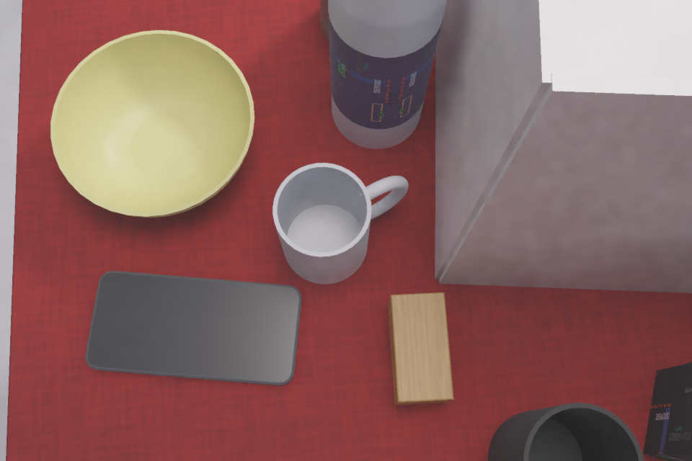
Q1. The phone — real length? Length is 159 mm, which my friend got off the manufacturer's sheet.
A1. 159 mm

